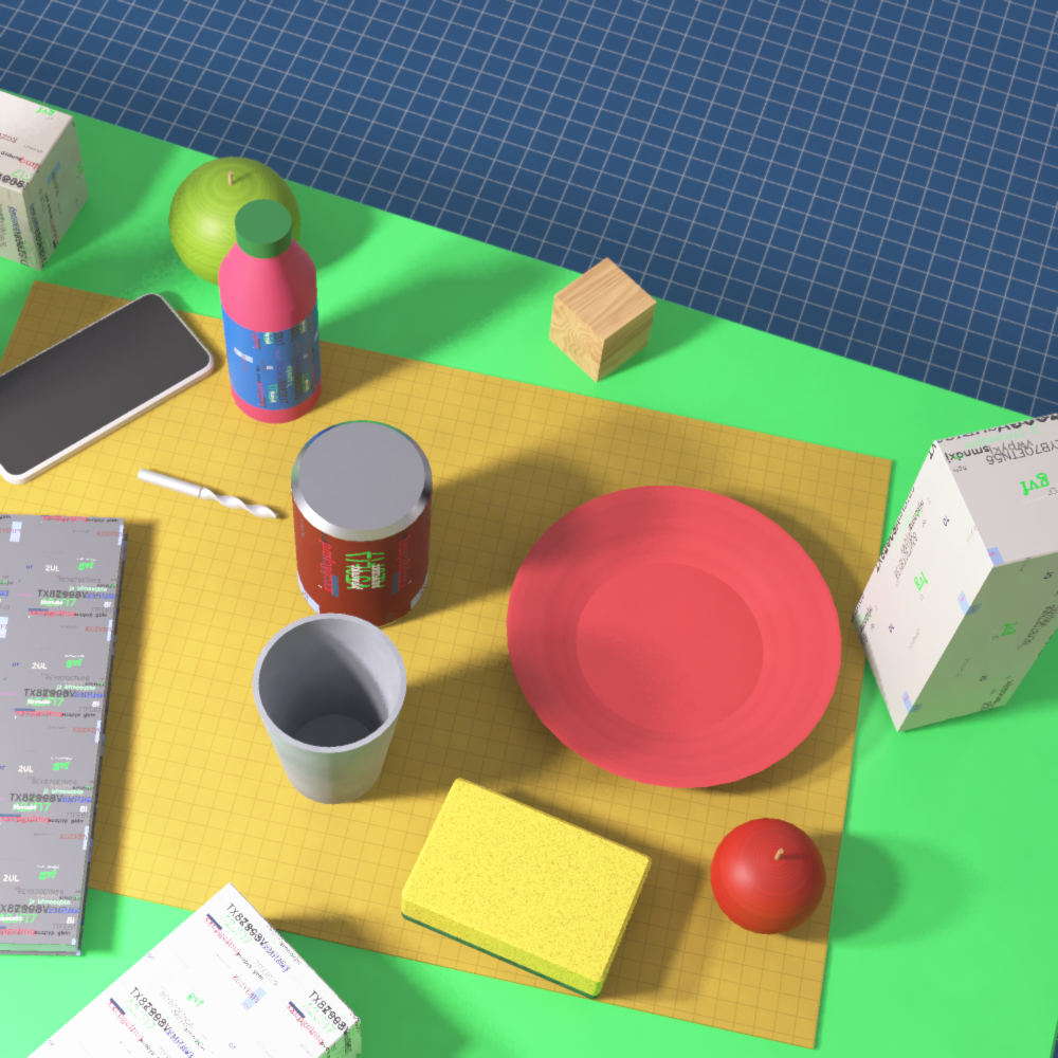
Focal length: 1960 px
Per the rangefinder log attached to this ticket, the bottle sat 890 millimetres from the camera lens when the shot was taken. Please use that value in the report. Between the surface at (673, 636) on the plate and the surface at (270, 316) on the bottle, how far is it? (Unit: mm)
238
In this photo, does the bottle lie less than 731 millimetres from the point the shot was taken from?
No.
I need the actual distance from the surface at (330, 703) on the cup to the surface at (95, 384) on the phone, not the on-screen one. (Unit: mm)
210
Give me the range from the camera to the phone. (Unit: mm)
964
